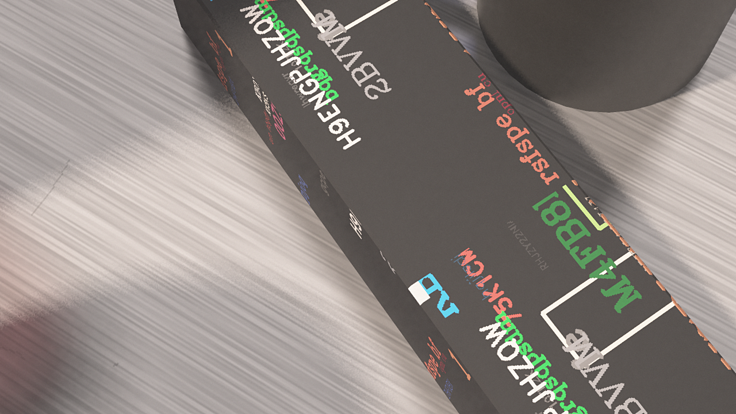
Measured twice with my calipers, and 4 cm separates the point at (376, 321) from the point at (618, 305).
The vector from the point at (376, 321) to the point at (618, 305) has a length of 4 cm.
